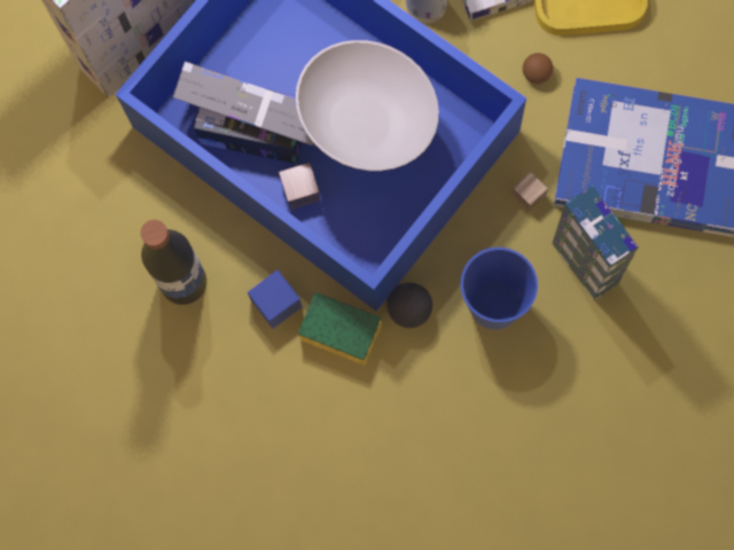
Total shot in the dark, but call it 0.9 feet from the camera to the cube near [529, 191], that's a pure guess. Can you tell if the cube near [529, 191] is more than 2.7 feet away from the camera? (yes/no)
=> Yes
